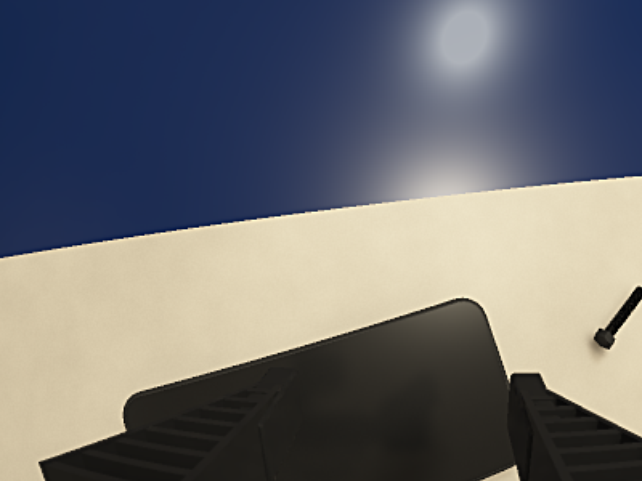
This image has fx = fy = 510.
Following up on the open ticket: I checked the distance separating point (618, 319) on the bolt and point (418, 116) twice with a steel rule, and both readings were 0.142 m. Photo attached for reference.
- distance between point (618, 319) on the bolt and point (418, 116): 0.142 m.
